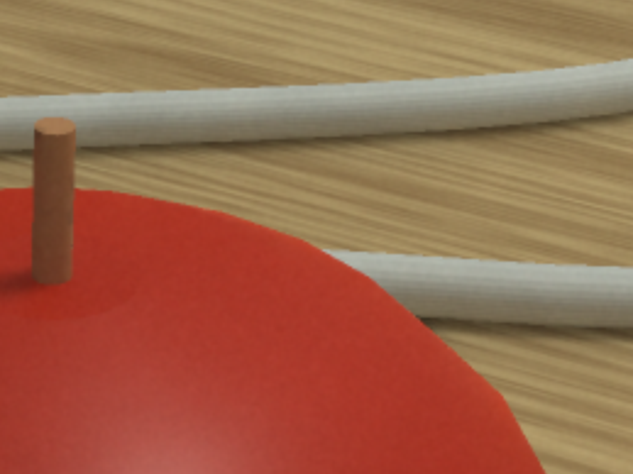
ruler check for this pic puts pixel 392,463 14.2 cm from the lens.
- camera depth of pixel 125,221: 15.5 cm
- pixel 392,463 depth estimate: 14.2 cm
